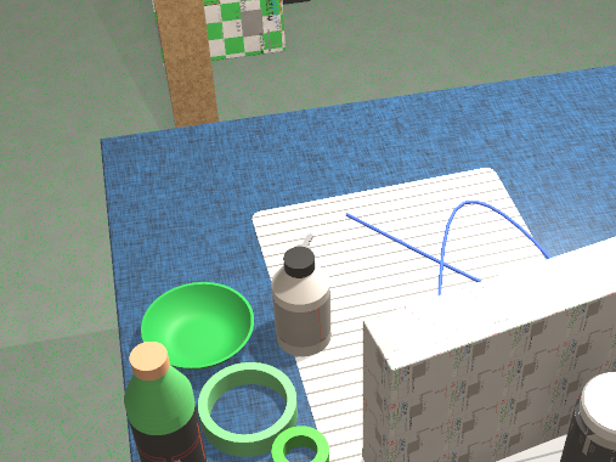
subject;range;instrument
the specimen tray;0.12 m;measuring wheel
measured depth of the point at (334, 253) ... 1.12 m
